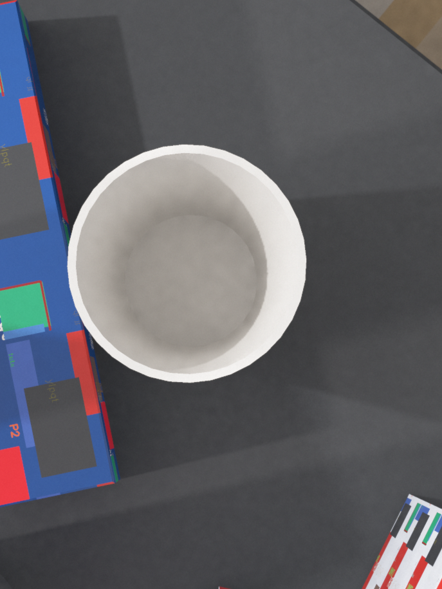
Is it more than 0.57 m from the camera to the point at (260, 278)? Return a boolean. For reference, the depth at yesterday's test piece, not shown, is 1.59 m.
true
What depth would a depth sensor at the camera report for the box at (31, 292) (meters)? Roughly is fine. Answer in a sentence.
That's 0.68 m.
